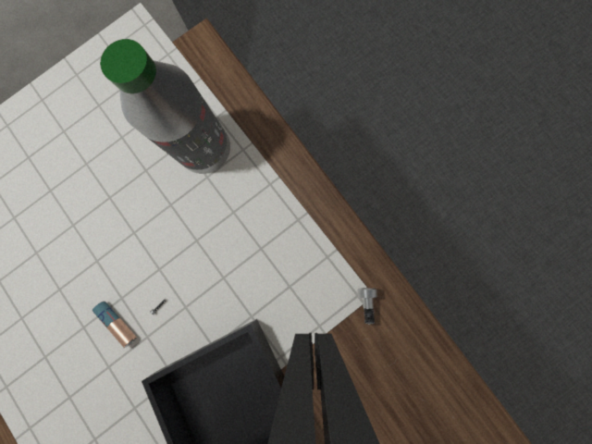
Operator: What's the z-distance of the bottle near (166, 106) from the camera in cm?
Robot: about 24.2cm
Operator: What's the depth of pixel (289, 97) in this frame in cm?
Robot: about 120.6cm
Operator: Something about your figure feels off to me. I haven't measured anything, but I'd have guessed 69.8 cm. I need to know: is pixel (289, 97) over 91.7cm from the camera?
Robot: yes
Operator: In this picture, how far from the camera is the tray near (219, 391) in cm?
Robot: about 32.8cm
